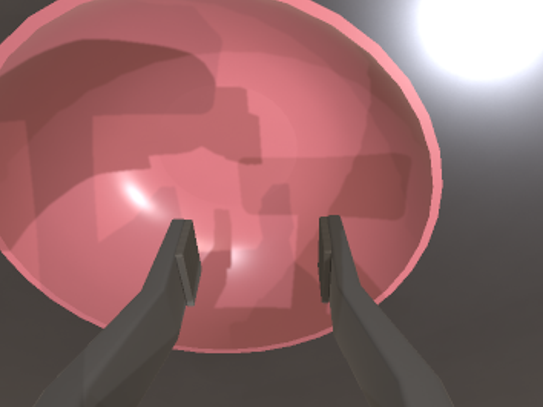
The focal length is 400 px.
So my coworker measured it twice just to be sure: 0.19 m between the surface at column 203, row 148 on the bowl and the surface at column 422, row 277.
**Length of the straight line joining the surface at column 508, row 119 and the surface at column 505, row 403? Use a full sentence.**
A straight line from the surface at column 508, row 119 to the surface at column 505, row 403 would be 0.332 m long.

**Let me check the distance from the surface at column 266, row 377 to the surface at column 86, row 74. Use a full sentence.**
A string stretched from the surface at column 266, row 377 to the surface at column 86, row 74 would measure 0.308 m.

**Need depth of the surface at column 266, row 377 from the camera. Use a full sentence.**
In camera coordinates, the surface at column 266, row 377 has a depth of 0.386 m.

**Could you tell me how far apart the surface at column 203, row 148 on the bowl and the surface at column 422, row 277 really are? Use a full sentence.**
A straight line from the surface at column 203, row 148 on the bowl to the surface at column 422, row 277 would be 0.19 m long.

